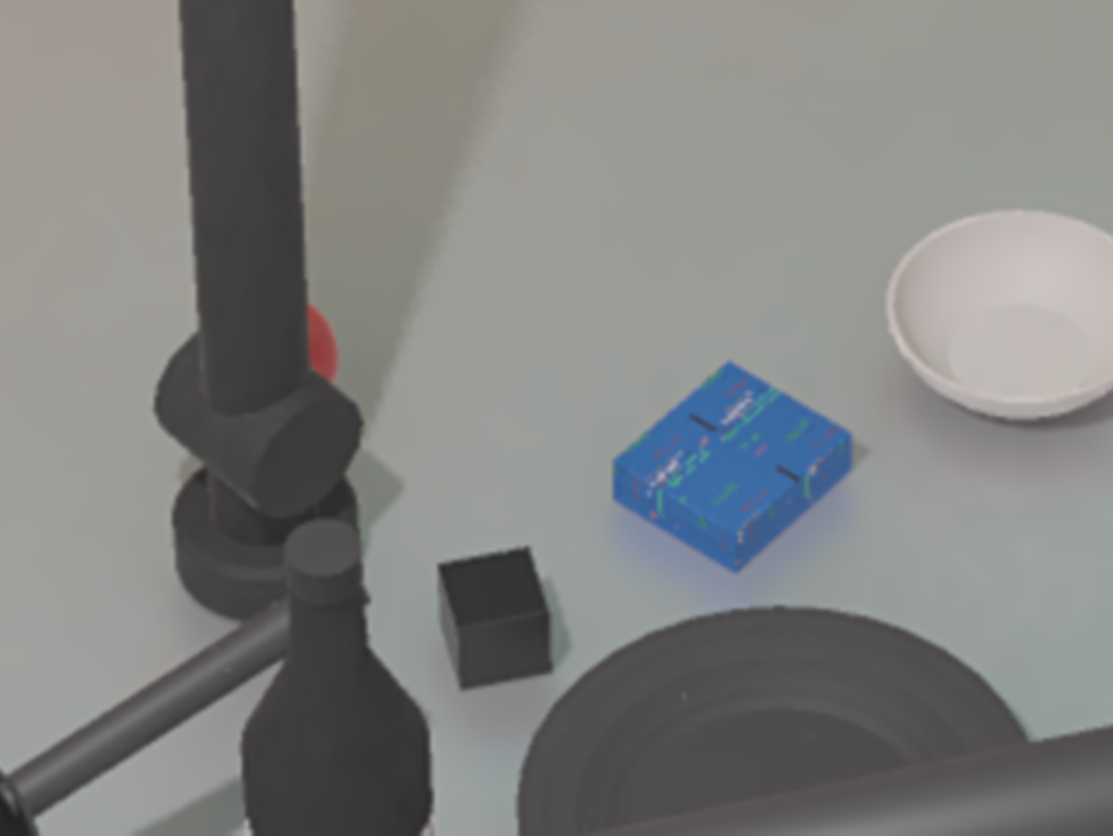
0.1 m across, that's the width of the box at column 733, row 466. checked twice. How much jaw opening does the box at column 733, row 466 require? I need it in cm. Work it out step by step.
Real span ≈ 10.0 cm, as given
No estimate is needed, so the answer is 10.0 cm.
